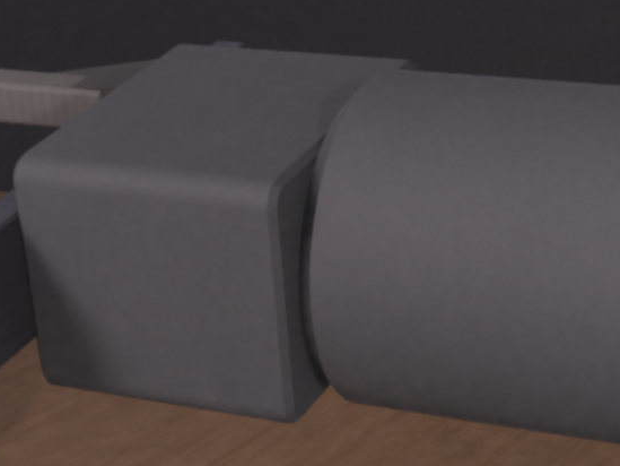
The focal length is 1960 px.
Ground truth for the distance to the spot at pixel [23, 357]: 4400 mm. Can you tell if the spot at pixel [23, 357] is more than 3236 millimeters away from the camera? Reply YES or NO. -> YES
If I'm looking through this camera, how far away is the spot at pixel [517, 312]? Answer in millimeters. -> 316
